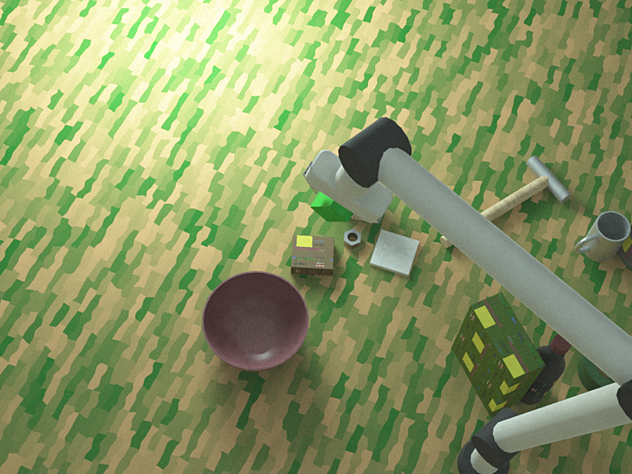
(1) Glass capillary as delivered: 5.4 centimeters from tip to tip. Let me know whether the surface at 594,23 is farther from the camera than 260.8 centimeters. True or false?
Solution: False
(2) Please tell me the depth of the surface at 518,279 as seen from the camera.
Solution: 111.1 centimeters
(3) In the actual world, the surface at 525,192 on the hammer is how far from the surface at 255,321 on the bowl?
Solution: 60 centimeters
